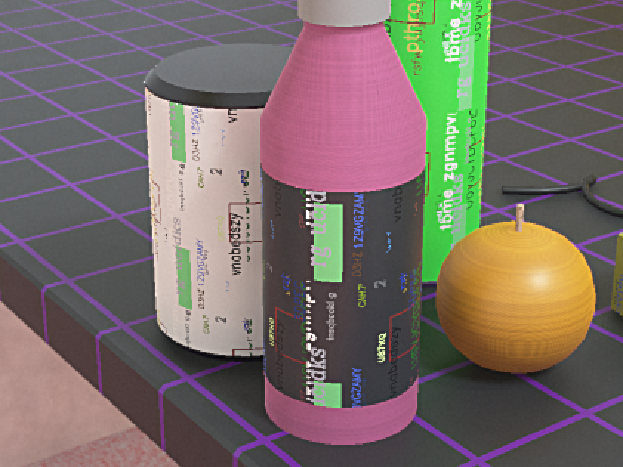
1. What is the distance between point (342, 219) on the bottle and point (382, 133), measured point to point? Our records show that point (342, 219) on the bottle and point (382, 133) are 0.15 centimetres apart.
About 3.1 centimetres, going by the photo. Is 0.15 centimetres a typo?
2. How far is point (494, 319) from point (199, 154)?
12.3 centimetres
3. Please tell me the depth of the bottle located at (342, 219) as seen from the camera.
42.1 centimetres
